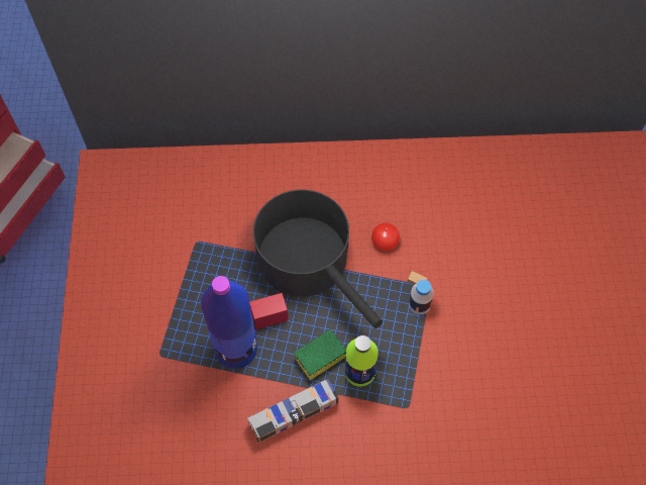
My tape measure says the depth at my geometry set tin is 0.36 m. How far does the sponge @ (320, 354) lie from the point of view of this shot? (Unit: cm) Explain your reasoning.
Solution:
Real size: about 6.2 cm
Edges: (312, 341), (328, 367)
Size in pixels = sqrt((328 - 312)^2 + (367 - 341)^2) = 31 px
Focal length: about 890 px
Distance from the camera = focal length * real size / size in pixels = 890 * 6.2 / 31 = 178.0 cm
